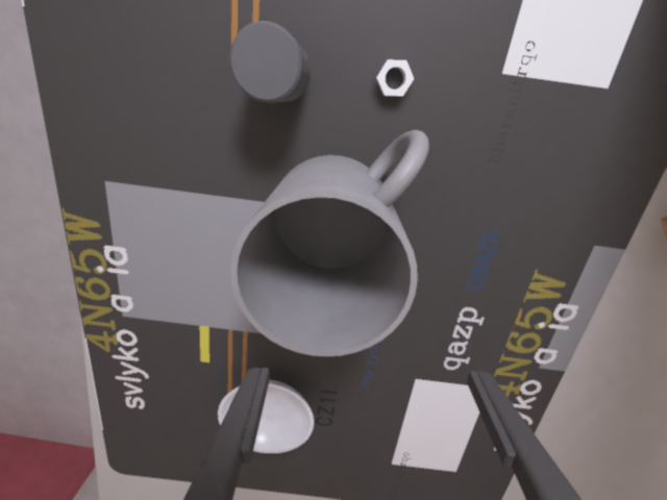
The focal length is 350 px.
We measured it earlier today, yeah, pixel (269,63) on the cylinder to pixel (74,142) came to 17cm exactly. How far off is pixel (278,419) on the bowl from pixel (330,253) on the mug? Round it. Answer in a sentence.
Going straight from pixel (330,253) on the mug to pixel (278,419) on the bowl covers 19cm.
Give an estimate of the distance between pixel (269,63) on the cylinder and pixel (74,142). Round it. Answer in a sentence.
A string stretched from pixel (269,63) on the cylinder to pixel (74,142) would measure 17cm.
